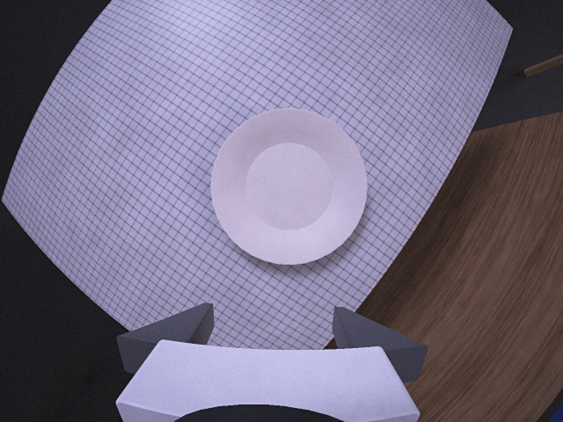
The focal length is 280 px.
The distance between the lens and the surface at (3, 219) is 1.14 metres.
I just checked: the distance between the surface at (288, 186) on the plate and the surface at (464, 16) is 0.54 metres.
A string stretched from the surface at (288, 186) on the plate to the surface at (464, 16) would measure 0.54 metres.
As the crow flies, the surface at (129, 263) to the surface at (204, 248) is 0.14 metres.
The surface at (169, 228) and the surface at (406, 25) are 0.55 metres apart.
